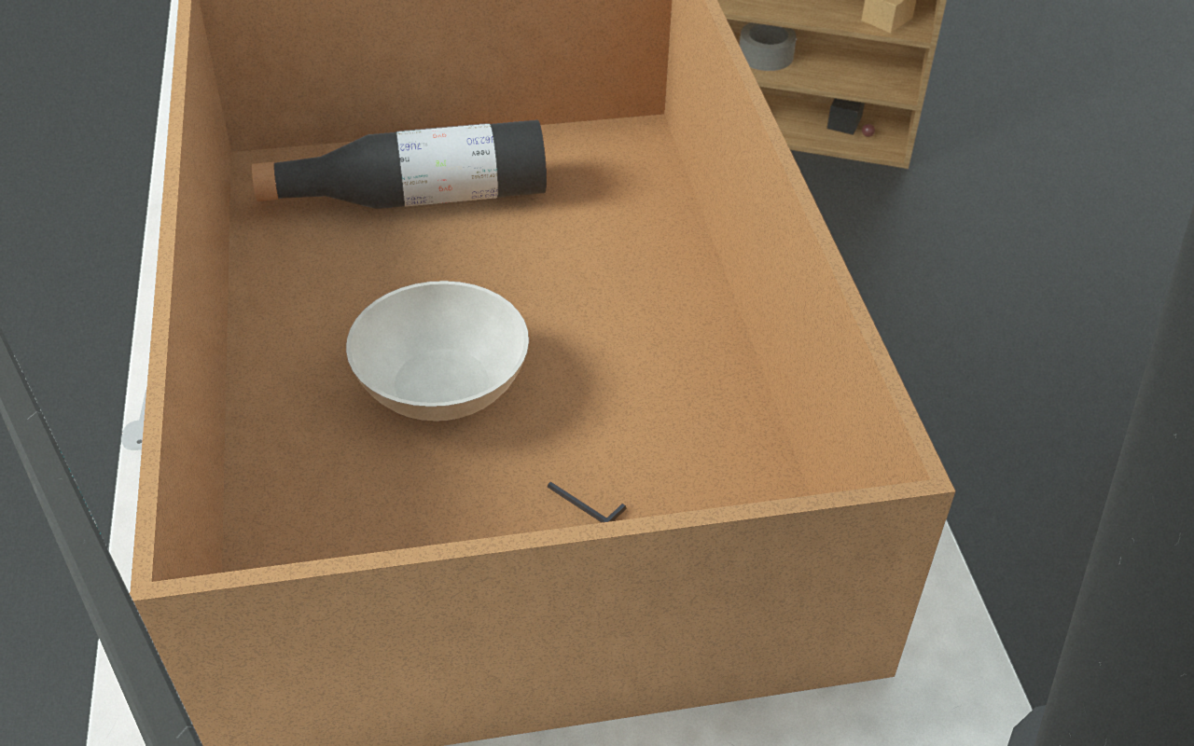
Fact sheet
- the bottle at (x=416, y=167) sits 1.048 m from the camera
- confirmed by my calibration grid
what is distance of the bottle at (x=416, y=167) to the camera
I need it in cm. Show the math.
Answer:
Depth = 104.8 cm (given)
So the depth is 104.8 cm.
